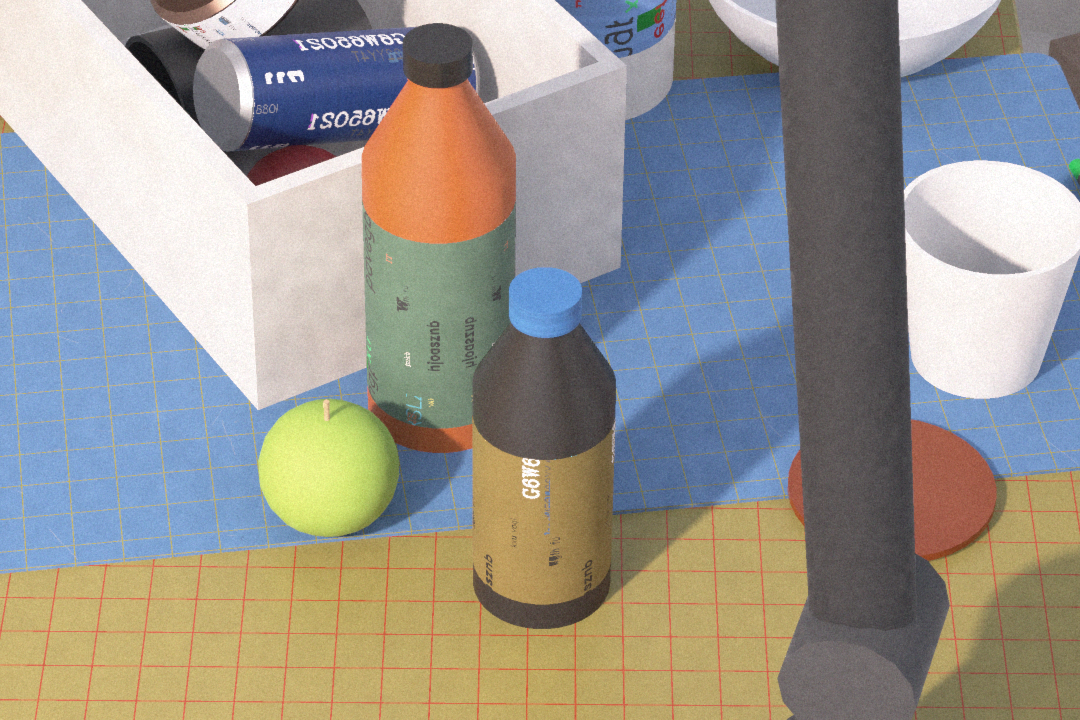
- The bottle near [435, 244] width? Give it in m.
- approximately 0.07 m
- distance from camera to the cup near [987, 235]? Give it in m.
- approximately 1.72 m
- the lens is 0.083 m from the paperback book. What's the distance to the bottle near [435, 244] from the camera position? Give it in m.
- approximately 1.58 m
